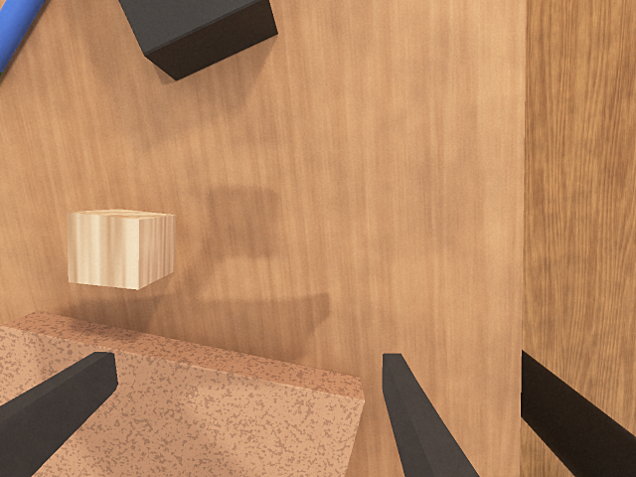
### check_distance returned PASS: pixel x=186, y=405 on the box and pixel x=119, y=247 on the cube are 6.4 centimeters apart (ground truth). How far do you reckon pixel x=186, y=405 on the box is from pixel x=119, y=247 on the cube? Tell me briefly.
It's 6.4 centimeters.

